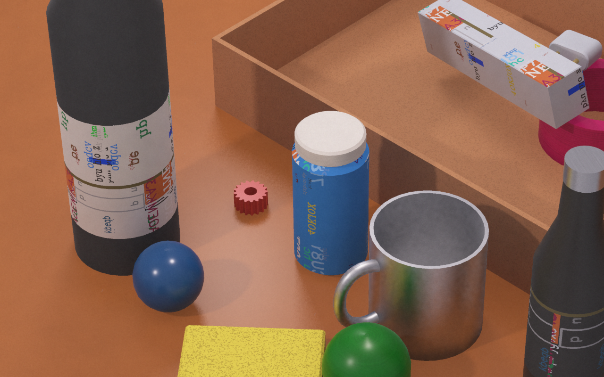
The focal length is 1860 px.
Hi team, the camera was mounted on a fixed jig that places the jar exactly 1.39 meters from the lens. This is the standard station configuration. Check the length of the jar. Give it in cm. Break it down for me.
Depth = 139.0 cm (as stated)
Edge pixels: (330, 110), (330, 274)
Size in the image = 274 - 110 = 164 px
True size = depth * size in the image / focal length = 139.0 * 164 / 1860 = 12.3 cm
